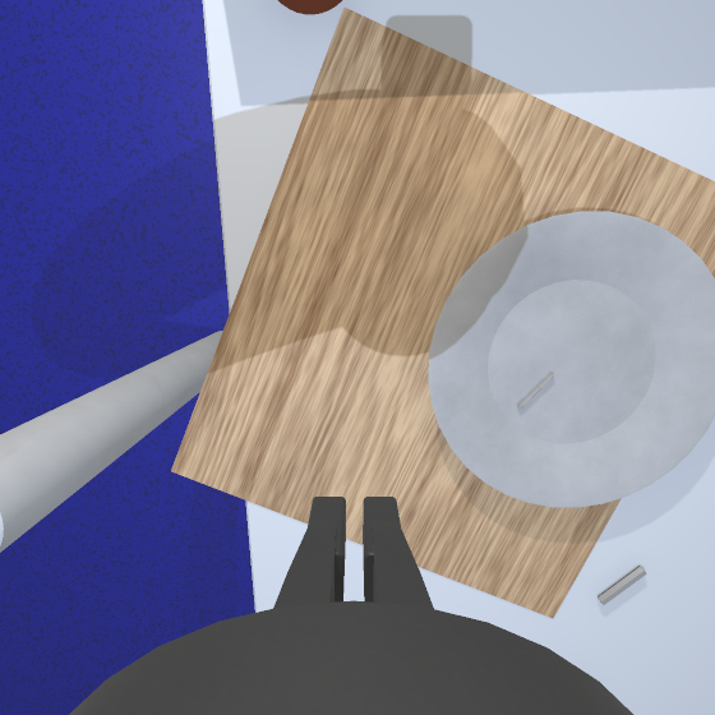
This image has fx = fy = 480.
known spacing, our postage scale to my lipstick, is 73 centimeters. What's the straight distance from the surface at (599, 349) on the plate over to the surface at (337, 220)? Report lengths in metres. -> 0.224
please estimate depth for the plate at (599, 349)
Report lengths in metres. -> 0.373
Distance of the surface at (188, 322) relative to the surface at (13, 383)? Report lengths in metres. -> 0.475
